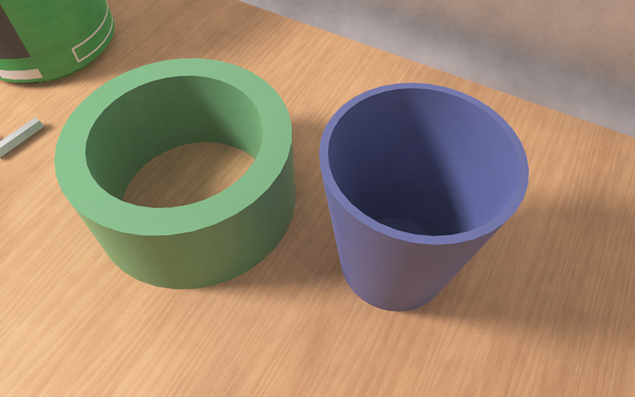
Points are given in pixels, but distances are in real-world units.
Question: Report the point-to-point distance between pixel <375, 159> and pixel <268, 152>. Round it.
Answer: 0.05 m

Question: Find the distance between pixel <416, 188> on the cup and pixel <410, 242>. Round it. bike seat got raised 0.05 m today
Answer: 0.08 m

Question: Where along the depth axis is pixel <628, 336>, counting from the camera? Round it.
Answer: 0.22 m

